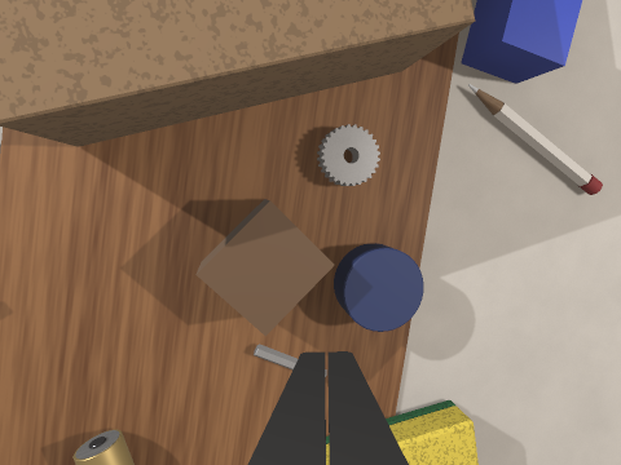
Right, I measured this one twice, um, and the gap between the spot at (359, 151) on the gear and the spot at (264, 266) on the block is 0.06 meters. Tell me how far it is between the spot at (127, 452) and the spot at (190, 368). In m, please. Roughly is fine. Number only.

0.04

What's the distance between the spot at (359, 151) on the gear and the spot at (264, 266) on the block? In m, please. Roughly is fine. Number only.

0.06

